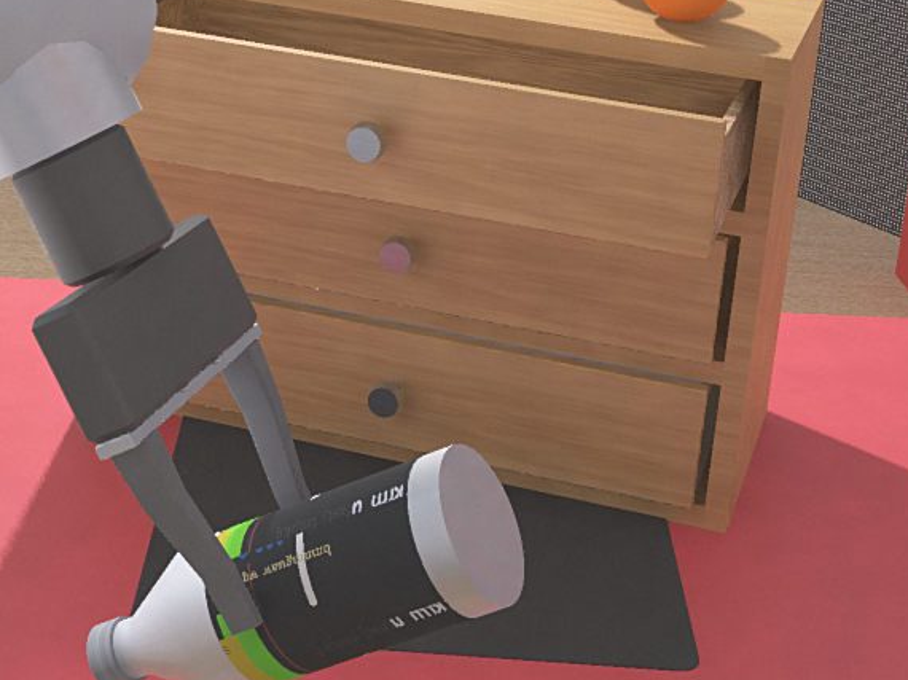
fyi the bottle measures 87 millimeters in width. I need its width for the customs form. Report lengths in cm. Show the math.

True size ≈ 8.7 cm (given)
So the width is 8.7 cm.
